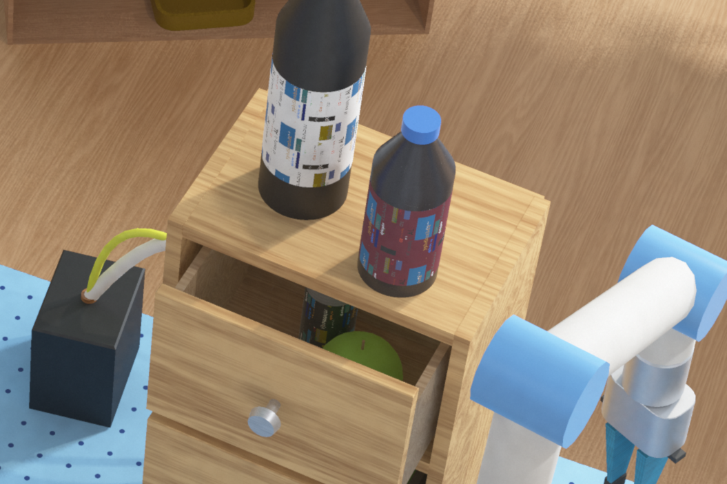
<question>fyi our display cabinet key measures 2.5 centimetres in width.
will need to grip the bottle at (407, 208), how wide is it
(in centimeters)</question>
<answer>7</answer>
